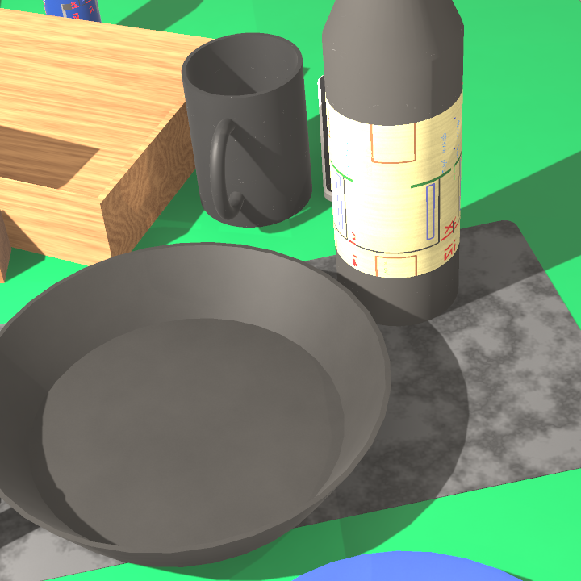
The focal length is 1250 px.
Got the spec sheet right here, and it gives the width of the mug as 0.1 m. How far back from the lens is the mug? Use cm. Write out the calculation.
Actual size = 10.0 cm (from the question)
Edge pixels: (191, 134), (307, 125)
Size in the image = sqrt((307 - 191)**2 + (134 - 125)**2) = 116 px
Depth = focal length * actual size / size in the image = 1250 * 10.0 / 116 = 107.8 cm
